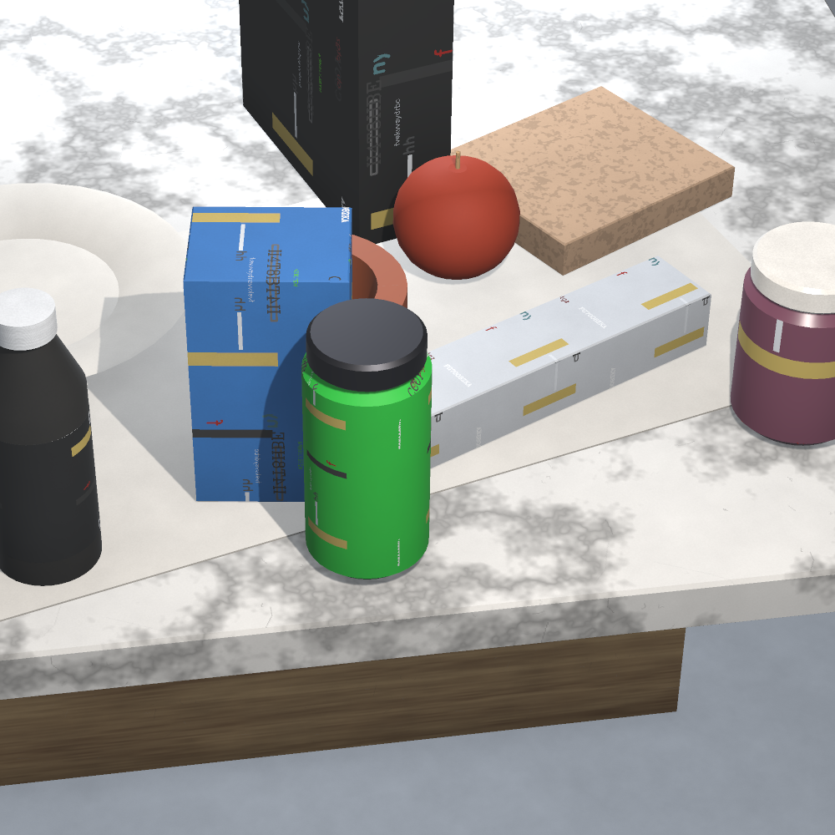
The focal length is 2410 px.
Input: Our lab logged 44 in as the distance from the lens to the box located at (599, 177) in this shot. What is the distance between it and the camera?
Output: 44 in.
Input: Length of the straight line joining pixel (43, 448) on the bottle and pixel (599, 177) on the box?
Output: 13.7 in.
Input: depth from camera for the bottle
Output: 34.6 in.
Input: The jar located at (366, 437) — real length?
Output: 4.3 in.
